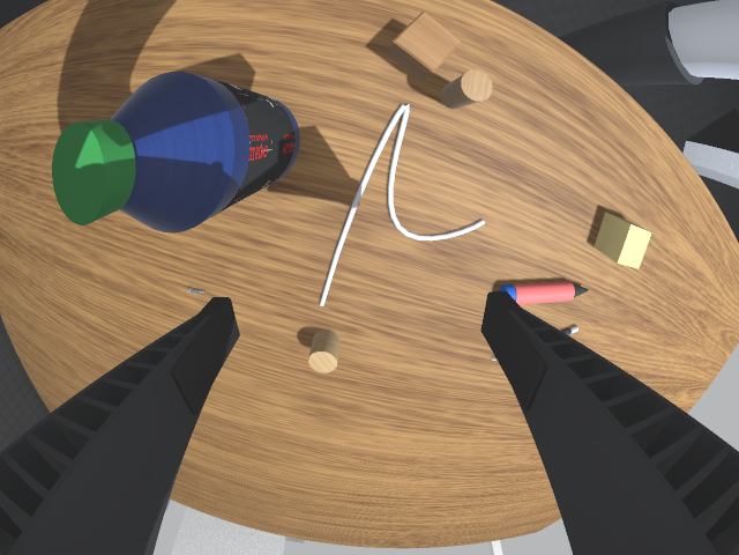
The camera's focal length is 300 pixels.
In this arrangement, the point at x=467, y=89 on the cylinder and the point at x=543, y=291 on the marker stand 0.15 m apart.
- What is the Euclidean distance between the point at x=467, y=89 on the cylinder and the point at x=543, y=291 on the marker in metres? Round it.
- Straight line: 0.15 m.
